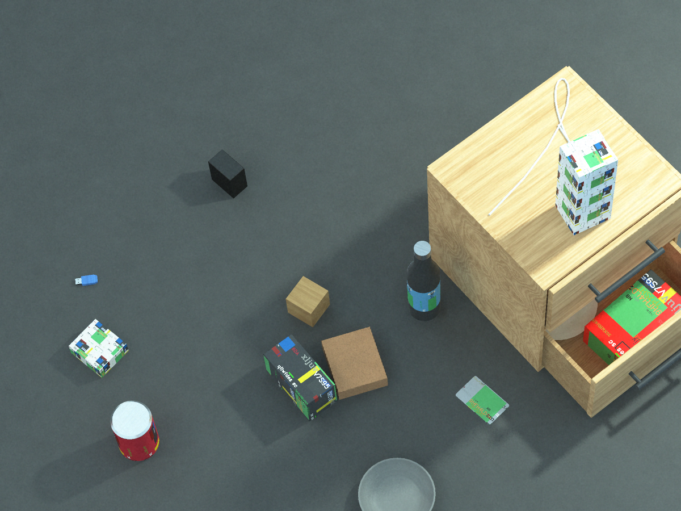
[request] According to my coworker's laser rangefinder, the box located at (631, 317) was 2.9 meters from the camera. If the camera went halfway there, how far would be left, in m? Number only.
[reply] 1.45
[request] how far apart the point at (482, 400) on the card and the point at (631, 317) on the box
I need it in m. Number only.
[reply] 0.23
